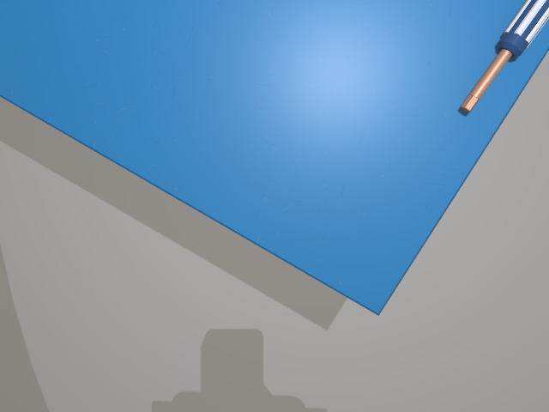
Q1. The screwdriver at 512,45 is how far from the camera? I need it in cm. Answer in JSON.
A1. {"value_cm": 30.3}

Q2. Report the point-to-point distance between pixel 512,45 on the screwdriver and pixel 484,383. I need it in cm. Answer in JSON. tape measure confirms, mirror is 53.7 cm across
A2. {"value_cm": 106.5}

